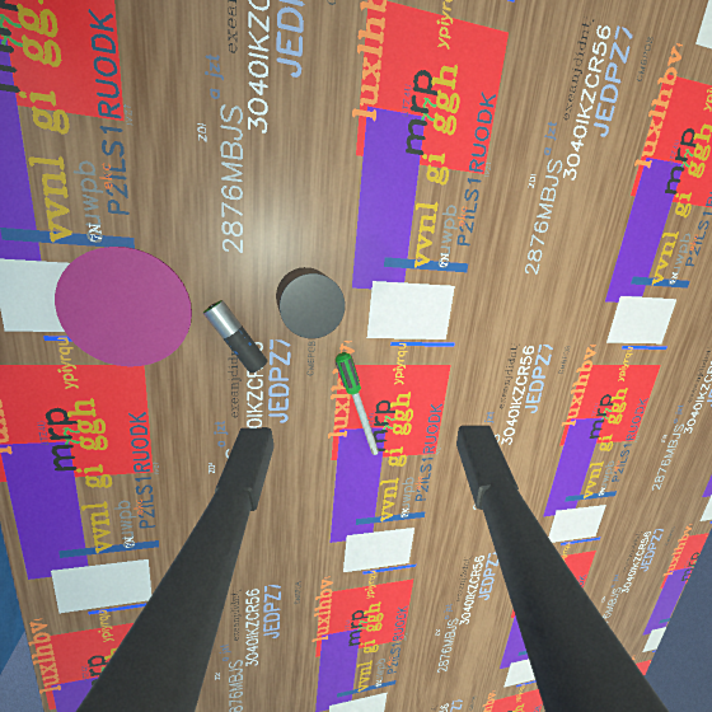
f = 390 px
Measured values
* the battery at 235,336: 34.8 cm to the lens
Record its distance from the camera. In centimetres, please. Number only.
34.8
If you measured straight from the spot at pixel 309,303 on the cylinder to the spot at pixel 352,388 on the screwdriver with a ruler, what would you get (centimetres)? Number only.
11.1
